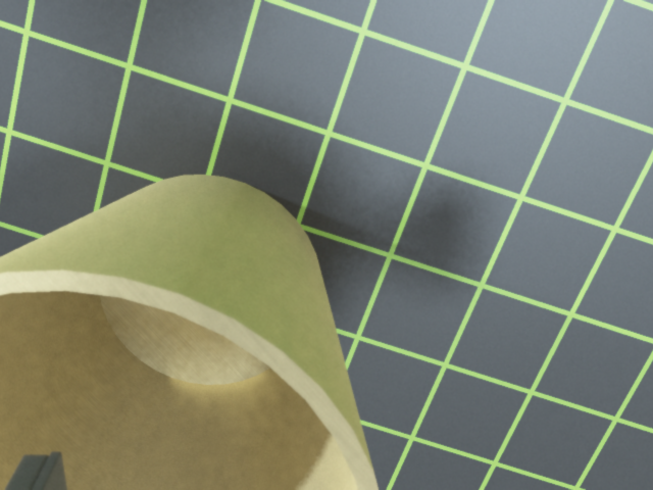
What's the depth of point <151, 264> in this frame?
Approx. 4.2 inches.
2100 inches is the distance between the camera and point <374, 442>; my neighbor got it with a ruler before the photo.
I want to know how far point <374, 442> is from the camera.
I think there's been a mix-up: it looks like 8.7 inches, not 2100 inches.
